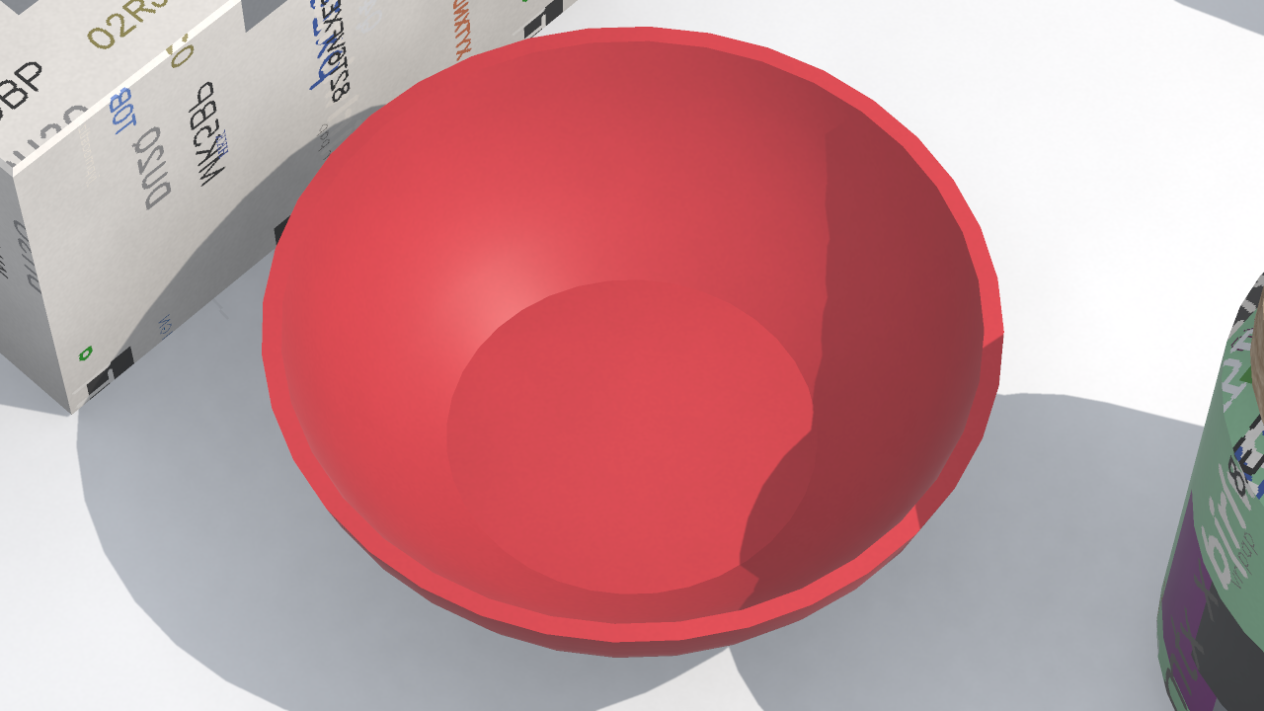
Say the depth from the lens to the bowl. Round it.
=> About 22 inches.
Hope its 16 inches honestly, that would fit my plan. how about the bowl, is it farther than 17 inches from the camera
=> Yes.
